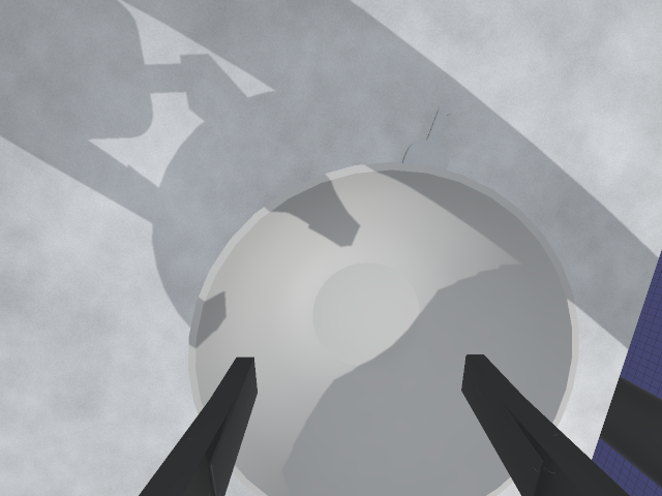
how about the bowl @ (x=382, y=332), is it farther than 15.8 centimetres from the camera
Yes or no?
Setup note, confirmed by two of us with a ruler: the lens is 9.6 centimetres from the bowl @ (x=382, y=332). no
